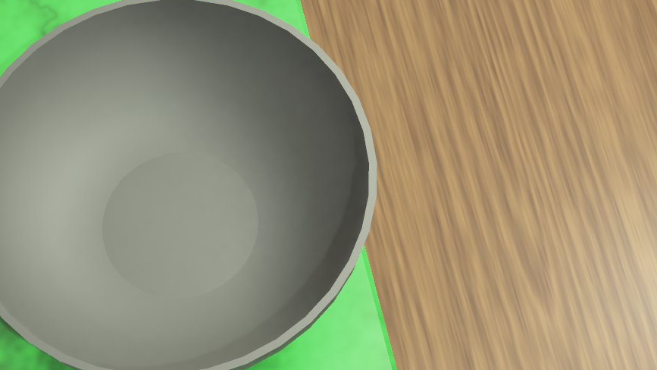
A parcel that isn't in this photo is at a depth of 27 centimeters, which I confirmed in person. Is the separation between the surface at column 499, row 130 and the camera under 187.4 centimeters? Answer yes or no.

Yes

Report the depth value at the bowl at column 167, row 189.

~64.8 centimeters

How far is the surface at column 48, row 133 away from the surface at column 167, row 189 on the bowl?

~5.3 centimeters

